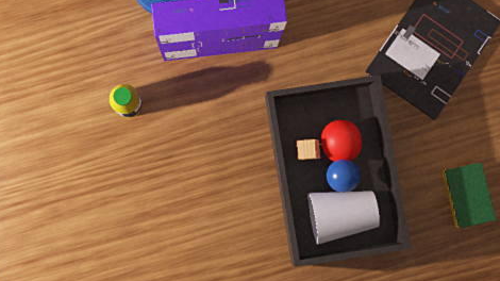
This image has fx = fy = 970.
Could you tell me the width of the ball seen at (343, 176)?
5 cm
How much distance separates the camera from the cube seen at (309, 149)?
167 cm
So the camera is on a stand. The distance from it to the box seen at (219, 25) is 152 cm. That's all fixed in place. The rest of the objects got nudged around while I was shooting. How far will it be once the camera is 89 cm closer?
63 cm
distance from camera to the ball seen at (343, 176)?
166 cm
